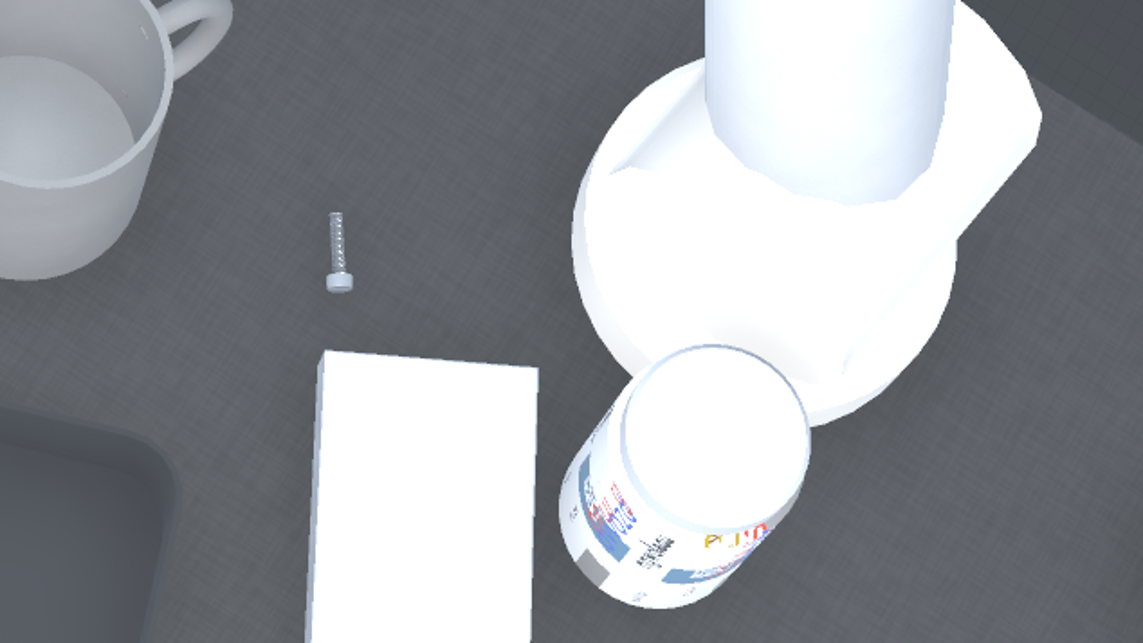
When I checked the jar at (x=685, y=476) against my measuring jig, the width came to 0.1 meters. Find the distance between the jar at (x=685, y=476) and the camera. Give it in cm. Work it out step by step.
Physical span ~ 10.0 cm, as given
Endpoints: (611, 408), (758, 543)
Span in pixels = sqrt((758 - 611)**2 + (543 - 408)**2) = 200 px
Focal length ~ 4580 px
Distance from the camera = focal length * physical span / span in pixels = 4580 * 10.0 / 200 = 229.0 cm
